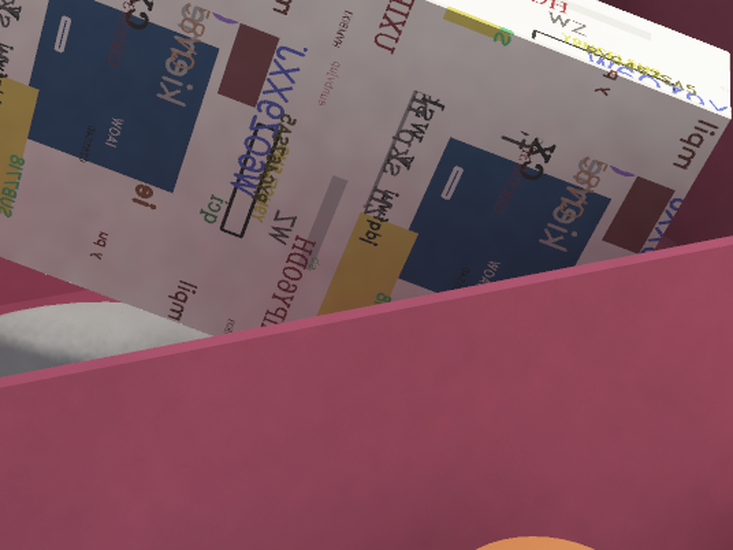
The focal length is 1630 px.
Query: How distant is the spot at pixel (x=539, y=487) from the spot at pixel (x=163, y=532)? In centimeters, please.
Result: 13.5 cm
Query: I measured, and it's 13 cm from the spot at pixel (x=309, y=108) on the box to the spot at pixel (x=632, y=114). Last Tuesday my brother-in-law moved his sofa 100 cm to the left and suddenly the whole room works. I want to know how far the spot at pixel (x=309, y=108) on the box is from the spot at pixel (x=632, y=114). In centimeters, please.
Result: 13 cm
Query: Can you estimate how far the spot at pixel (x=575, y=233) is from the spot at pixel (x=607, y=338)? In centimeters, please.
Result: 12.9 cm
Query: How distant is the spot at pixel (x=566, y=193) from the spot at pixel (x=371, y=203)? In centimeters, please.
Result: 8.3 cm
